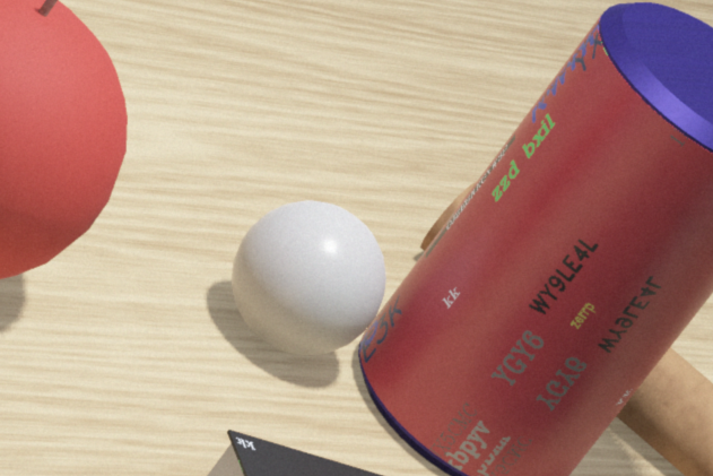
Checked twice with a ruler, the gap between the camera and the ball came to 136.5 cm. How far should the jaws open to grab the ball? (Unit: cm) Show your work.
Distance = 136.5 cm (as stated)
Edge pixels: (232, 278), (385, 278)
Apparent size = 385 - 232 = 153 px
Focal length ≈ 4400 px
Real size = distance × apparent size / focal length = 136.5 × 153 / 4400 = 4.7 cm
